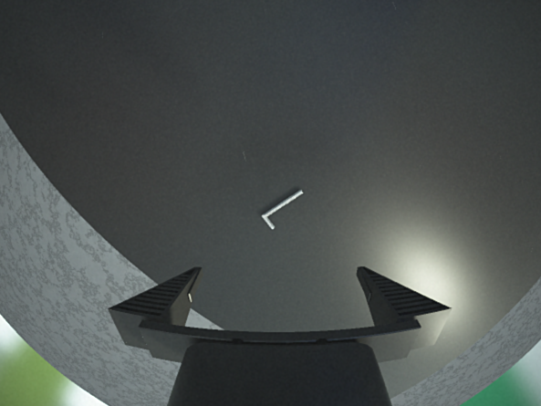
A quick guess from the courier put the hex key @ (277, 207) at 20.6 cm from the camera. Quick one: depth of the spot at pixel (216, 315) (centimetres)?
About 28.8 centimetres.

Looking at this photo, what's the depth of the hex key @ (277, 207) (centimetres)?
About 23.2 centimetres.

